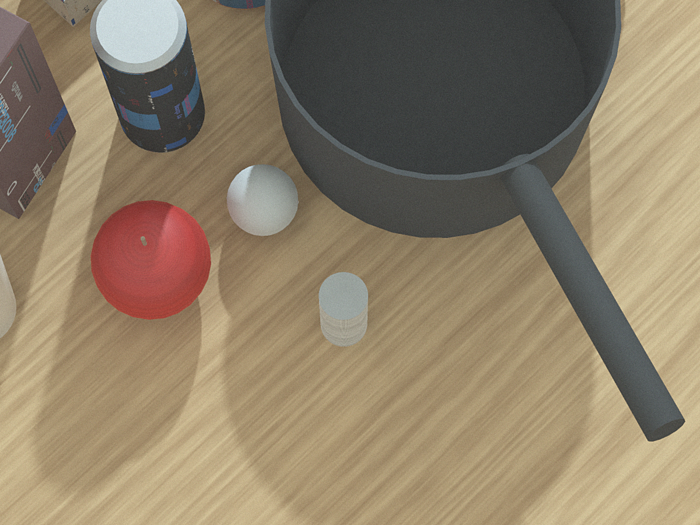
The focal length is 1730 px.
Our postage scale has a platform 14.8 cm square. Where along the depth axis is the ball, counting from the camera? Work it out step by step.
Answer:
Actual size ≈ 4.2 cm
Edges: (237, 175), (287, 224)
Apparent size = √((287 - 237)² + (224 - 175)²) = 70 px
Depth = focal length · actual size / apparent size = 1730 · 4.2 / 70 = 103.8 cm
